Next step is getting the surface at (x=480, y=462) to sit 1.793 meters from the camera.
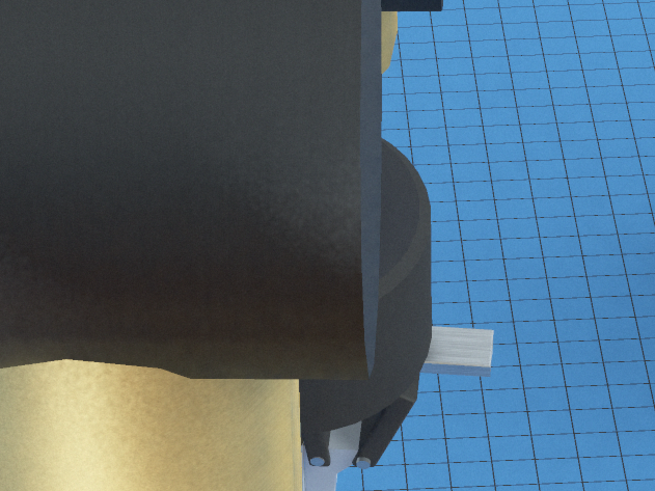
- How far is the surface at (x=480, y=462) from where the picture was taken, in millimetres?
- Around 2689 mm.
